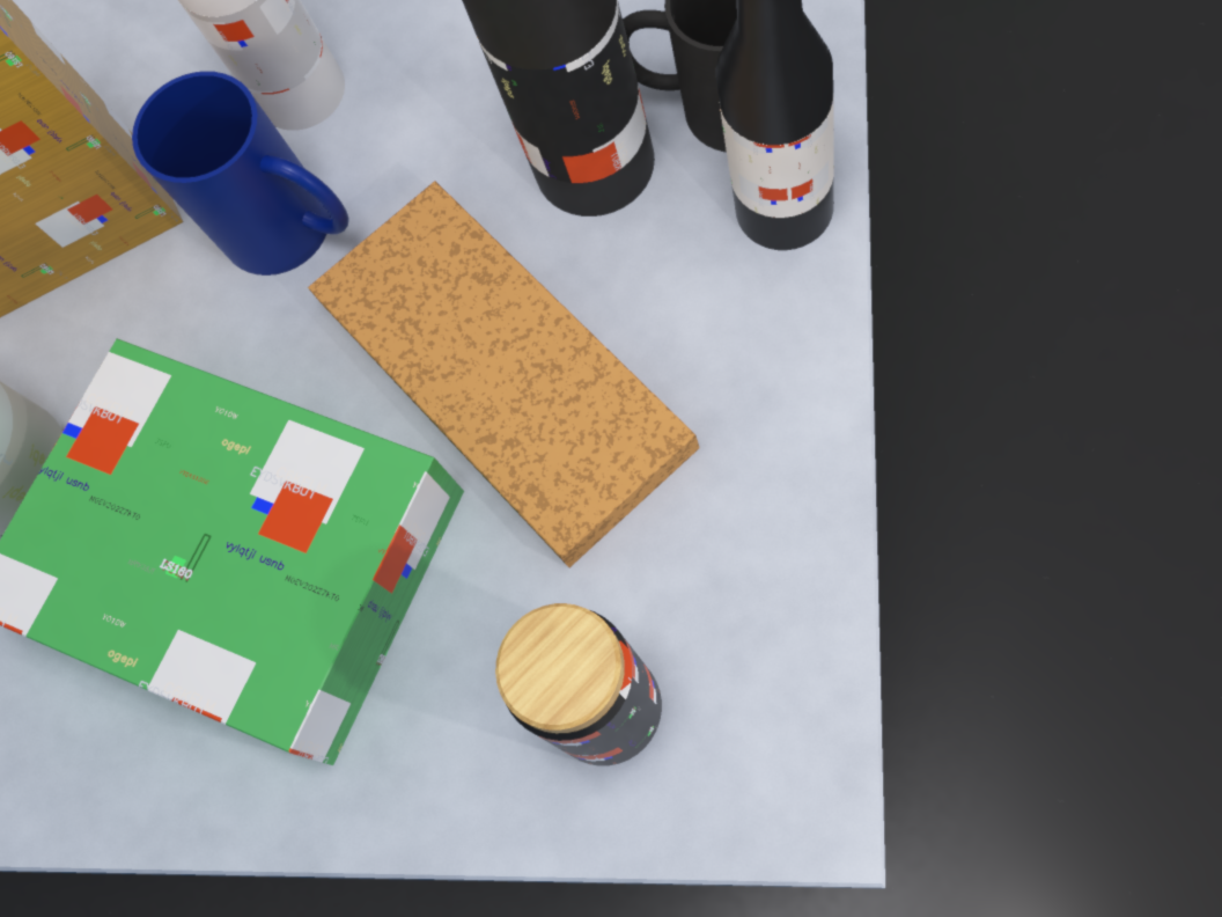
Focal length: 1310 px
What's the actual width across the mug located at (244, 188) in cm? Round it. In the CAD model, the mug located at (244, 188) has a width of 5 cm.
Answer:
5
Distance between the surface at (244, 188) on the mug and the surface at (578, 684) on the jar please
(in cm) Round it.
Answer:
26
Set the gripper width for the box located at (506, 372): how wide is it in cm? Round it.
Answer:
7
